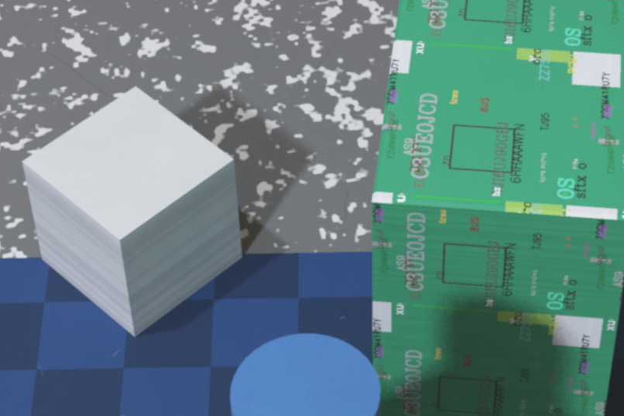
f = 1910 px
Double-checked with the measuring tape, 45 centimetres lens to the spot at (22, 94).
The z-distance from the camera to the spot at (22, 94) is 45 centimetres.
